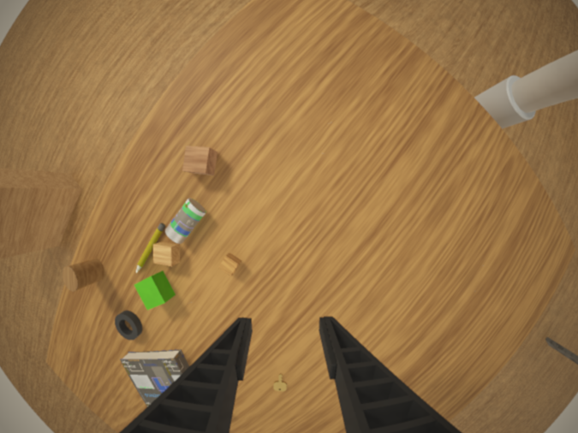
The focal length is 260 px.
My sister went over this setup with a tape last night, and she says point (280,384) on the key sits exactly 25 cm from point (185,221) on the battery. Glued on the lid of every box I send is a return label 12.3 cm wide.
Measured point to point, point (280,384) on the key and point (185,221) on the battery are 25 cm apart.
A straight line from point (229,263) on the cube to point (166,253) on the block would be 7.8 cm long.
